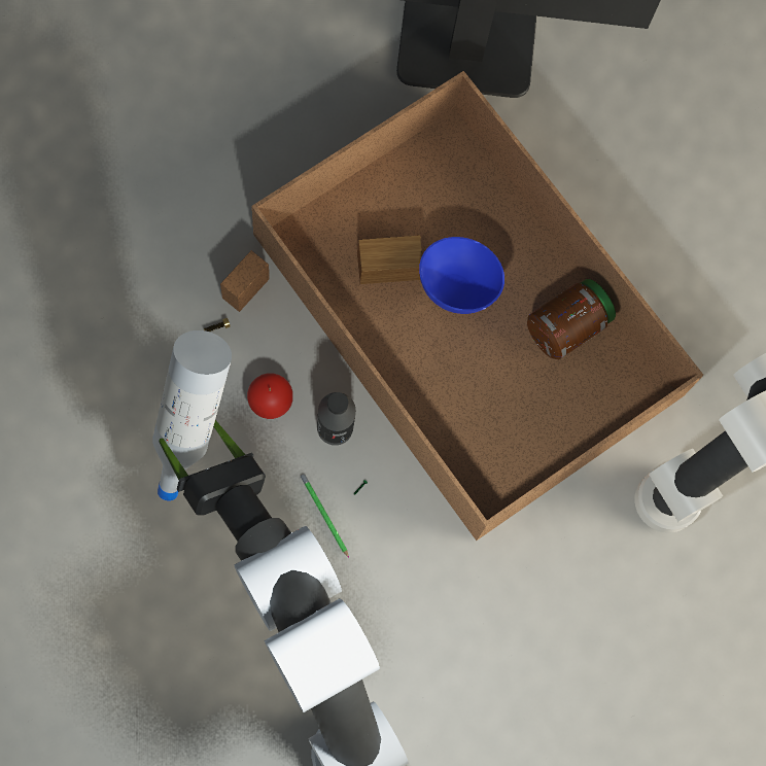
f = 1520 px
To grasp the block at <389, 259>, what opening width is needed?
The width across the block at <389, 259> works out to 0.07 m.
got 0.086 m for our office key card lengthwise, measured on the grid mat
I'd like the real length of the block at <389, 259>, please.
The true length of the block at <389, 259>, not its pixel size, is 0.1 m.
